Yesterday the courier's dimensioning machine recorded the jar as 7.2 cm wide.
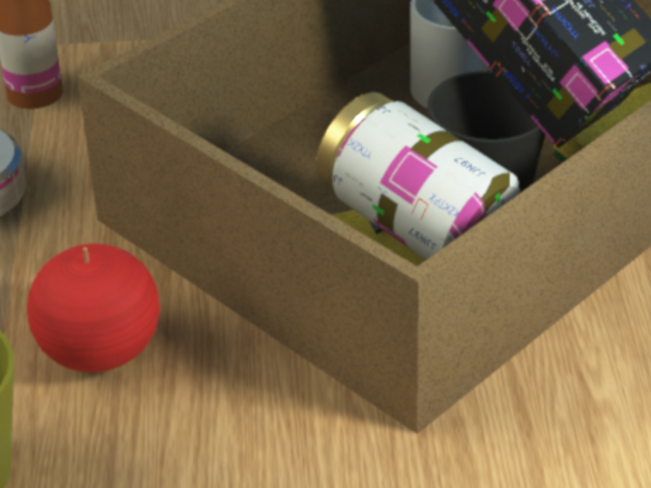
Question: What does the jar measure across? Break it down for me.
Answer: Actual size ~ 7.2 cm (from the question)
So the width is 7.2 cm.
